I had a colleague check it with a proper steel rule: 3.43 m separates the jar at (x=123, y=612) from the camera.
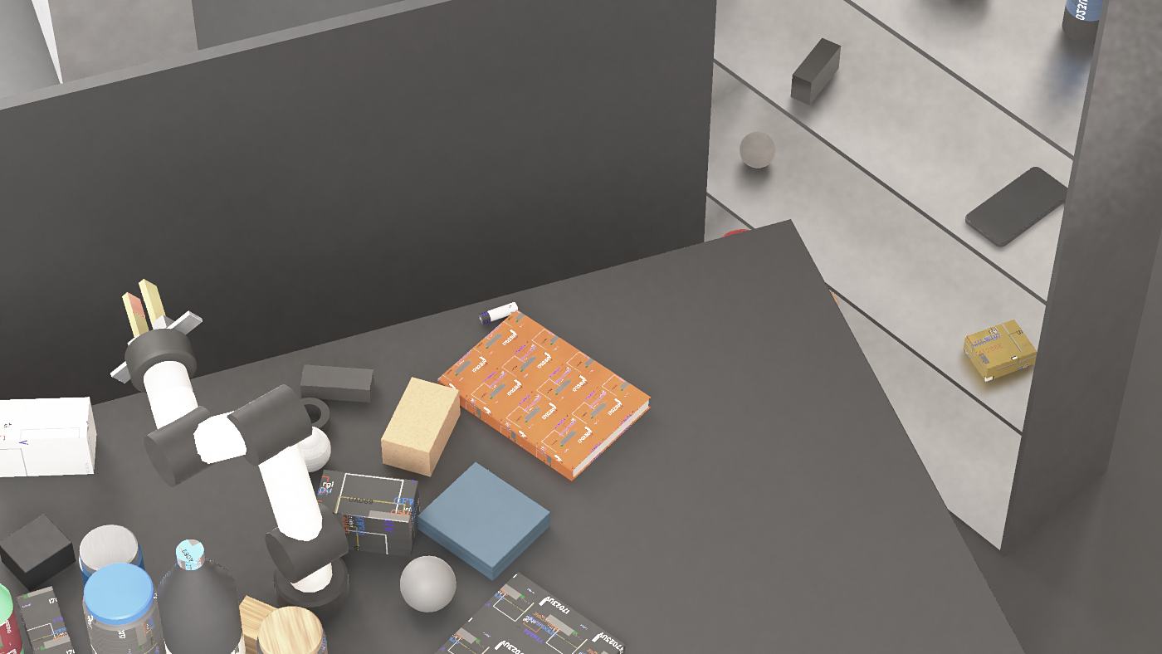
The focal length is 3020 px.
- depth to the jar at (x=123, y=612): 3.43 m
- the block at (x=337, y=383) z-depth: 3.79 m
